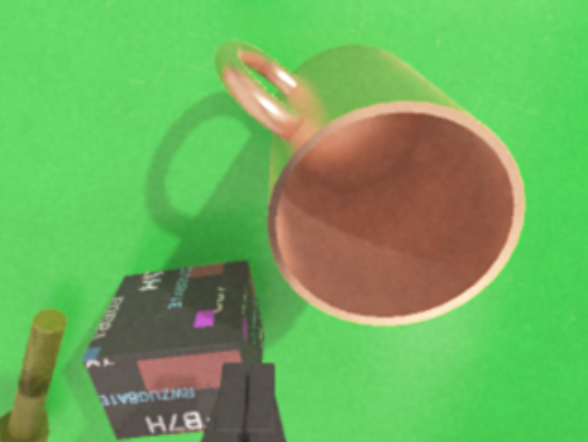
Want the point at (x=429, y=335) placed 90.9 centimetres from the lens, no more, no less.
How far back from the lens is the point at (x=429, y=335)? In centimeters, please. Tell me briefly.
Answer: The depth of the point at (x=429, y=335) is 32.2 centimetres.
